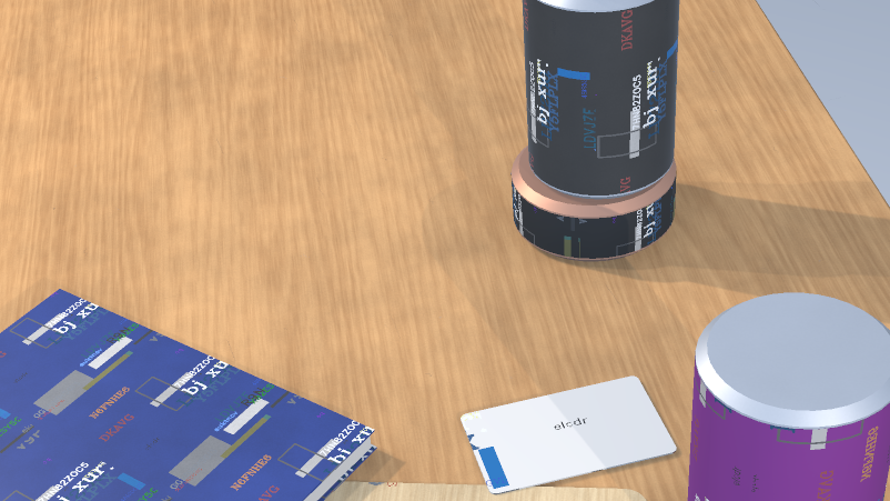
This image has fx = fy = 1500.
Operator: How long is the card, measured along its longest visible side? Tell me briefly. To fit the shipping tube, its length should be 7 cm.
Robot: The longest visible dimension of the card is 8.6 cm.
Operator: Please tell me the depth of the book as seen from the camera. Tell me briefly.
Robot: The camera depth at the book is 67.9 cm.
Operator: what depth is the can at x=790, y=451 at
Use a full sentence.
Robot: Along the camera's viewing axis, the can at x=790, y=451 is 52.9 cm out.
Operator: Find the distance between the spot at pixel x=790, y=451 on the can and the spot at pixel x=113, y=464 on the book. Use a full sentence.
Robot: The vector from the spot at pixel x=790, y=451 on the can to the spot at pixel x=113, y=464 on the book has a length of 30.4 cm.
